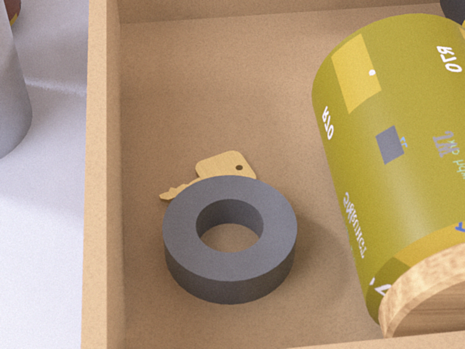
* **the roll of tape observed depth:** 13.4 inches
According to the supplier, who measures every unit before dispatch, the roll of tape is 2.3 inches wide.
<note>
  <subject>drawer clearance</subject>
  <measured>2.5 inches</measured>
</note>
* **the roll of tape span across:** 2.3 inches
